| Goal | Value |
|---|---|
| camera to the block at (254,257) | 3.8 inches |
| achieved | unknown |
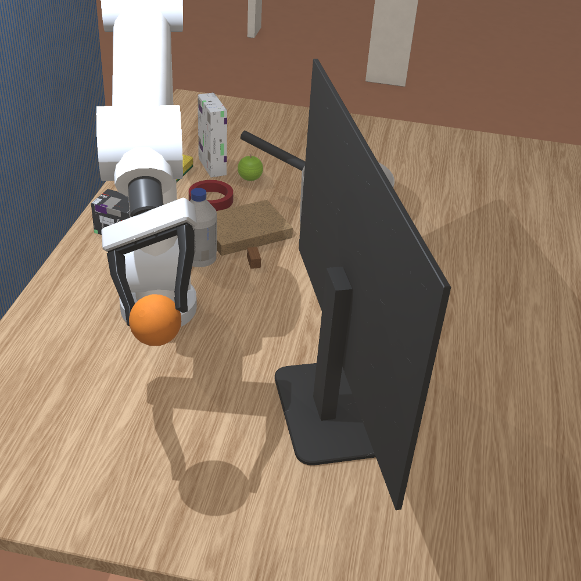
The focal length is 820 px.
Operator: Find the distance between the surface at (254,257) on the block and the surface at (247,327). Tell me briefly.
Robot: That's roughly 7.6 inches.
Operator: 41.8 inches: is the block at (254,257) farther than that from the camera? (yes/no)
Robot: Yes
